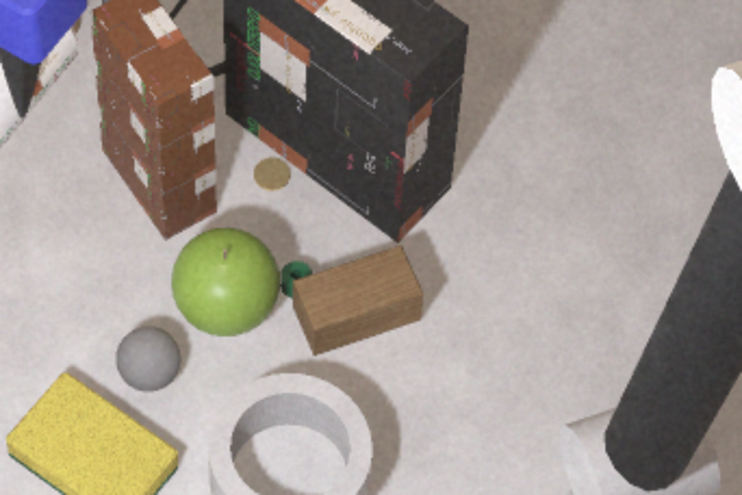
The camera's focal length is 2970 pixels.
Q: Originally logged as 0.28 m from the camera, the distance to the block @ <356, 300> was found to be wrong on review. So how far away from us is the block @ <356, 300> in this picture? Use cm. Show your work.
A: Real size ≈ 5.3 cm
Edges: (346, 263), (370, 337)
Size in pixels = √((370 - 346)² + (337 - 263)²) = 78 px
Distance from the camera = focal length × real size / size in pixels = 2970 × 5.3 / 78 = 201.8 cm
